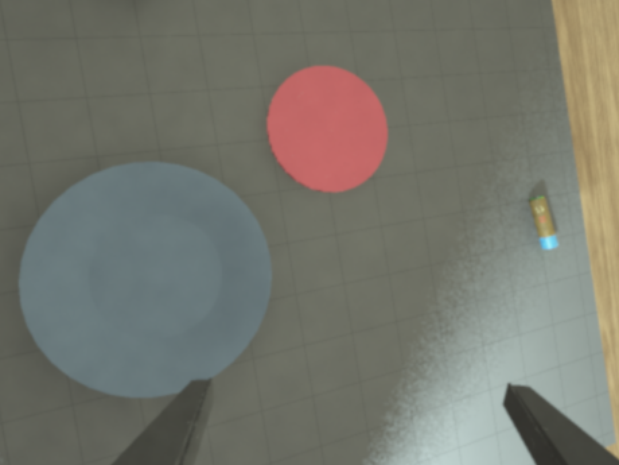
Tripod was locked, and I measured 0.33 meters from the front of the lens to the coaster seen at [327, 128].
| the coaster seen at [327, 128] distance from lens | 0.33 meters. |
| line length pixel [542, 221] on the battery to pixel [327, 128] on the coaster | 0.23 meters. |
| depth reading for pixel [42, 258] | 0.26 meters. |
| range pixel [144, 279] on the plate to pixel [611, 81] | 1.61 meters. |
